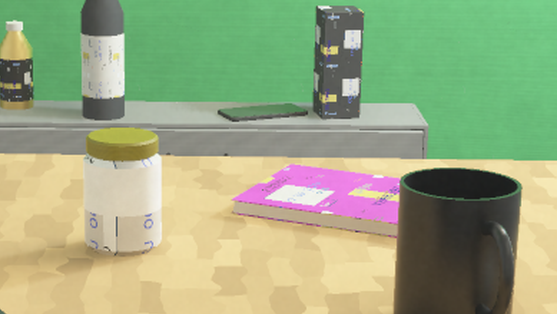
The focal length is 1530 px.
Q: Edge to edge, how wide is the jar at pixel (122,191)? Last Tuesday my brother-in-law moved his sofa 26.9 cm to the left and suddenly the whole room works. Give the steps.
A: Distance ≈ 126.0 cm
Edge pixels: (83, 192), (161, 192)
Size in the image = 161 − 83 = 78 px
True size = distance × size in the image ÷ focal length = 126.0 × 78 ÷ 1530 = 6.4 cm
